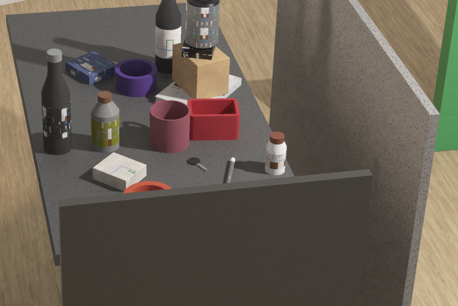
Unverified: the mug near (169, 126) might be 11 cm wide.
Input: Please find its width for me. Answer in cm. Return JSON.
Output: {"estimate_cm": 8}
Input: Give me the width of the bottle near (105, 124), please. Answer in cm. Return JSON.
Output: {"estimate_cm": 6}
